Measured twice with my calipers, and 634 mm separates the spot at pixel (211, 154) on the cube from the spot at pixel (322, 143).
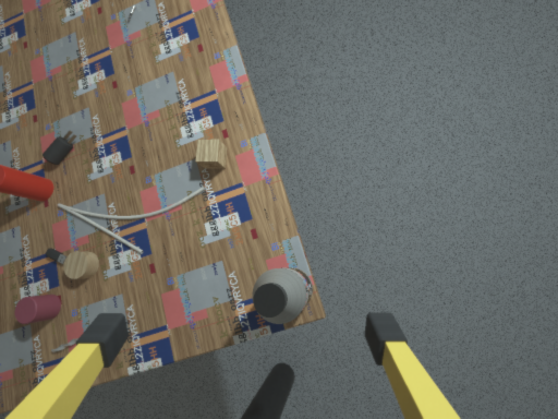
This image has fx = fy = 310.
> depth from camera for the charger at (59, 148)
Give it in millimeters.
373 mm
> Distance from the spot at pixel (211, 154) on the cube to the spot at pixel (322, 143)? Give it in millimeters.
634 mm
